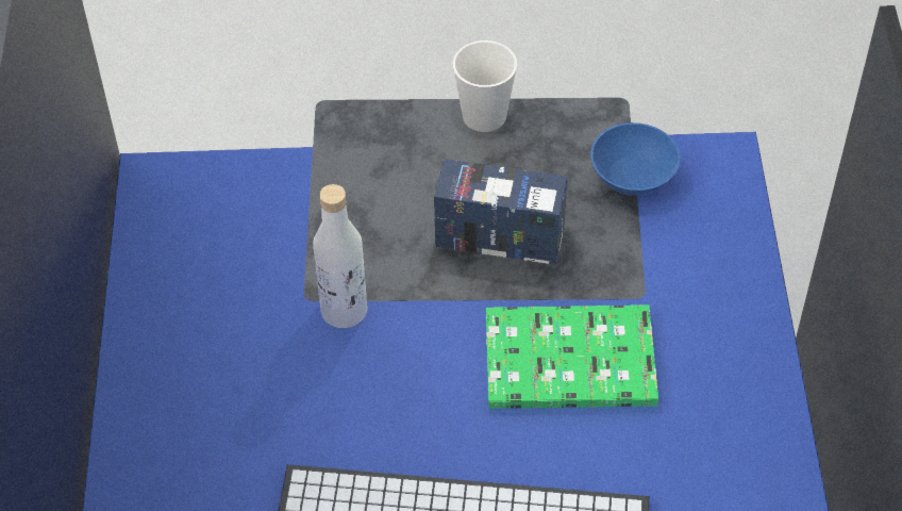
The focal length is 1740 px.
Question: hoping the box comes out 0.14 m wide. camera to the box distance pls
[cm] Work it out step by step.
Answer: Physical size ~ 16.7 cm
Edge pixels: (434, 202), (564, 220)
Size in the image = sqrt((564 - 434)**2 + (220 - 202)**2) = 131 px
Depth = focal length * physical size / size in the image = 1740 * 16.7 / 131 = 221.8 cm
